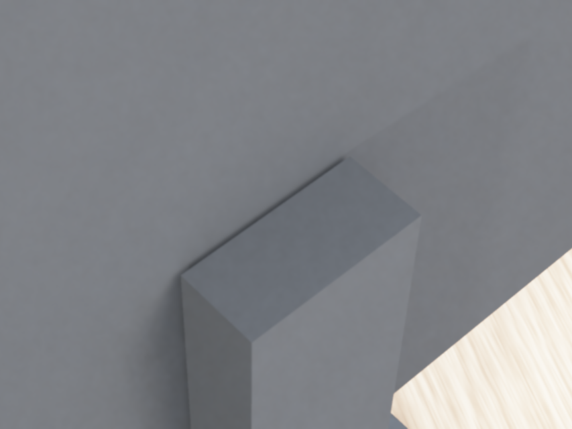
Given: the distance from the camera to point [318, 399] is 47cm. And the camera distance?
47cm
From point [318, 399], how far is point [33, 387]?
~10.7cm
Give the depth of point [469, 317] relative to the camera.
~63.3cm
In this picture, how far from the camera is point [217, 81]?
~37.4cm
